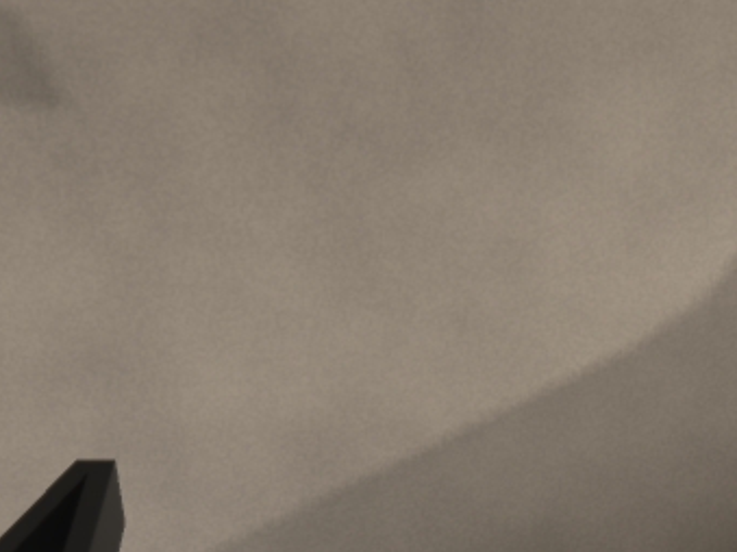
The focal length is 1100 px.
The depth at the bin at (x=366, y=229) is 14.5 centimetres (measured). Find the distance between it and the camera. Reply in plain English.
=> It's 14.5 centimetres, as stated.
